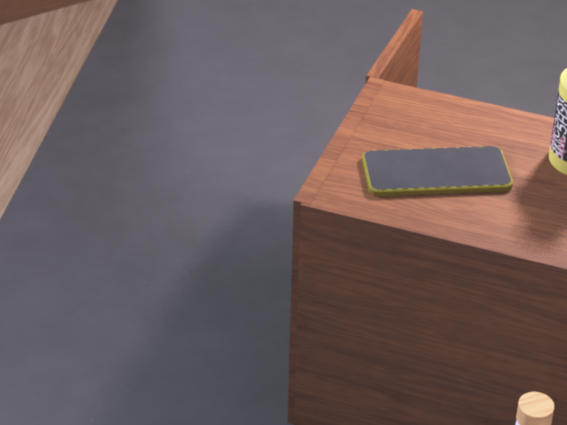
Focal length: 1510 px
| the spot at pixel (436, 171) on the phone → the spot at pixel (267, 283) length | 0.4 m |
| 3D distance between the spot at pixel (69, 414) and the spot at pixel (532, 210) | 0.6 m |
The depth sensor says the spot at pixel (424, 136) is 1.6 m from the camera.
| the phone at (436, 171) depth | 1.5 m |
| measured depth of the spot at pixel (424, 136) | 1.6 m |
